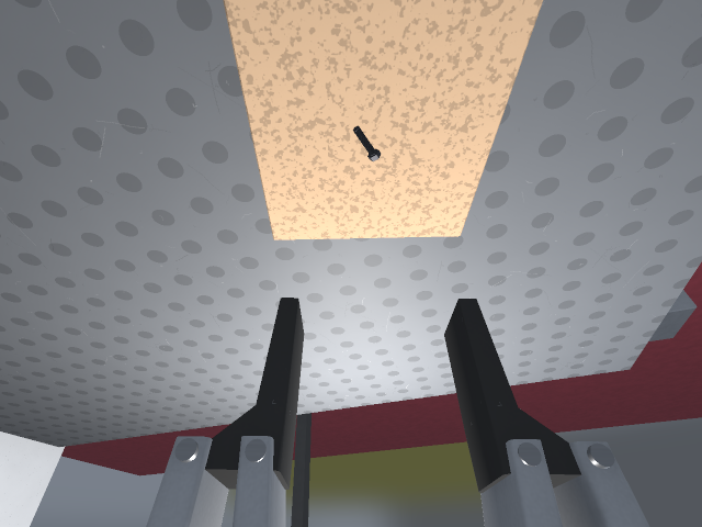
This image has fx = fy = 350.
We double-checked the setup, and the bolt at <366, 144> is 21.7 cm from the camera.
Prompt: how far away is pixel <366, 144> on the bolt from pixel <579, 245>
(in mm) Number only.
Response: 248

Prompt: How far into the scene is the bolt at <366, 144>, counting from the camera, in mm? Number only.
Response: 217

